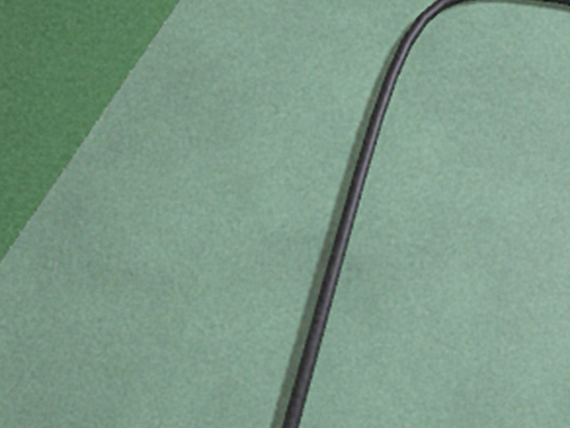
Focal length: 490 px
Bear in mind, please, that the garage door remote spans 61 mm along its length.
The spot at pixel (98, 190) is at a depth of 200 mm.
